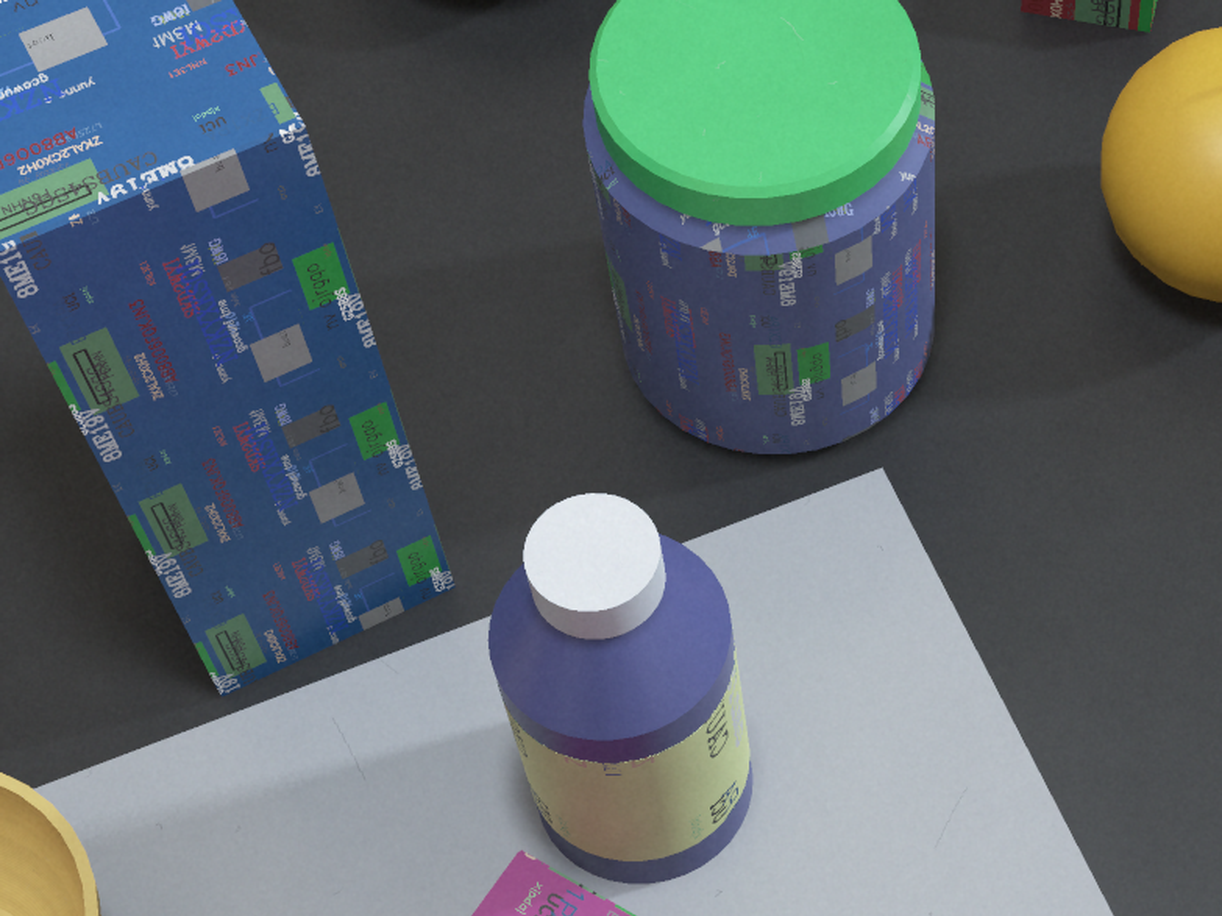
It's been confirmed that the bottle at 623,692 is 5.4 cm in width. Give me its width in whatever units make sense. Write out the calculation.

True size = 5.4 cm (as stated)
There's nothing to calculate: the width is 5.4 cm.
